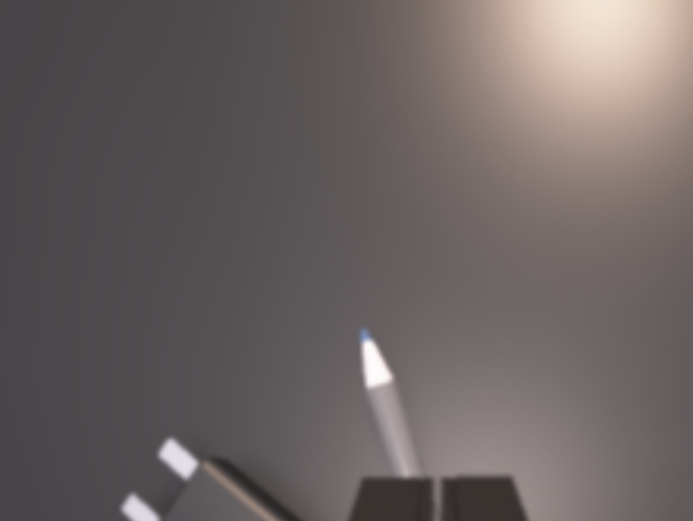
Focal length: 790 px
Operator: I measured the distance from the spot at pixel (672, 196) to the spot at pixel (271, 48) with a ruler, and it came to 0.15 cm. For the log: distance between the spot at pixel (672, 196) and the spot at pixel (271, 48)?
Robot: I think there's been a mix-up: it looks like 0.15 meters, not 0.15 cm.
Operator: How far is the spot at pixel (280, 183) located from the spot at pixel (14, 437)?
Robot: 0.13 meters.
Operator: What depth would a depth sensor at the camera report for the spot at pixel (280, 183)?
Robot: 0.27 meters.
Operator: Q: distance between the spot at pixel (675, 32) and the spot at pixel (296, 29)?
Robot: 0.14 meters.
